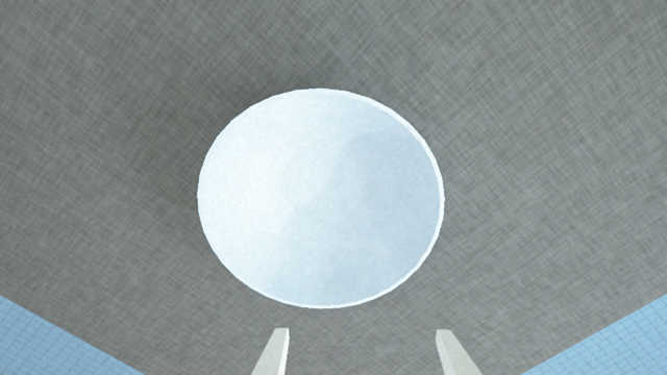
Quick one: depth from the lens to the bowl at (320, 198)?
Depth: 29.9cm.
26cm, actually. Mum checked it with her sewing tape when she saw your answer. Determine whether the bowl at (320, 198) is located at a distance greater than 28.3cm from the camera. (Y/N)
N
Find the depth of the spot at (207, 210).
It's 21.6cm away.
